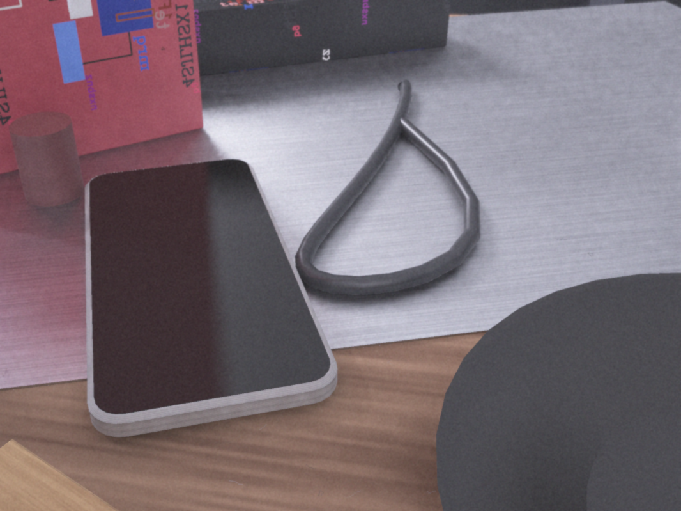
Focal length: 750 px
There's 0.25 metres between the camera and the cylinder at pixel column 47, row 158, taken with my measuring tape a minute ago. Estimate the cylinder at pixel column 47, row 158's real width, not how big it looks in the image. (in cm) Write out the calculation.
Depth ≈ 25.0 cm (given)
Edge pixels: (17, 164), (77, 152)
Size in pixels = √((77 - 17)² + (164 - 152)²) = 61 px
Actual size = depth × size in pixels / focal length = 25.0 × 61 / 750 = 2.0 cm
